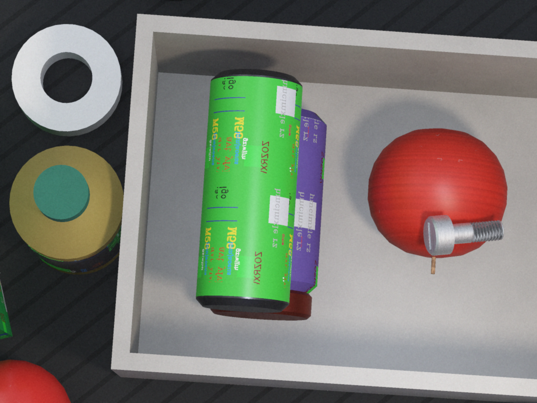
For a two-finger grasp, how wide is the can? 0.052 m
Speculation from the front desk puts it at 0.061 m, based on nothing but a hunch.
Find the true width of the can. 0.052 m
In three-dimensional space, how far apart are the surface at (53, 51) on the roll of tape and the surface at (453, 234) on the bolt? 0.276 m
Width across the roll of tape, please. 0.067 m
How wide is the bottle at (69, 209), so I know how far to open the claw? 0.064 m
